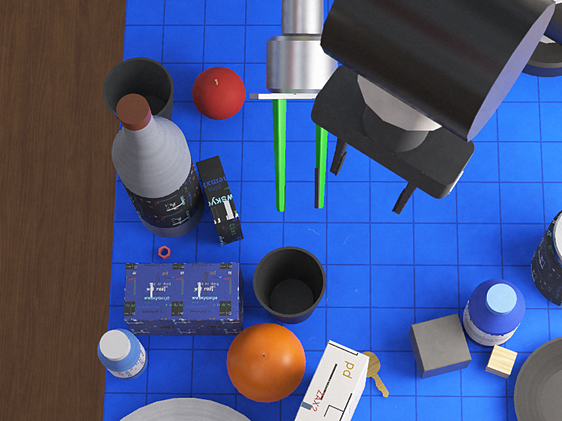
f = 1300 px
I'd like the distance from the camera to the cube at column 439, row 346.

roughly 1.366 m

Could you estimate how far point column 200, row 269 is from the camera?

roughly 1.369 m

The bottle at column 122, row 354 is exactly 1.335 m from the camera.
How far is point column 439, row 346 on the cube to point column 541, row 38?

roughly 0.377 m

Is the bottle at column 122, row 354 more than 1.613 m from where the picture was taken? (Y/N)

N

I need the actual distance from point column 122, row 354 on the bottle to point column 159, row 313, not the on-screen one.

roughly 0.058 m

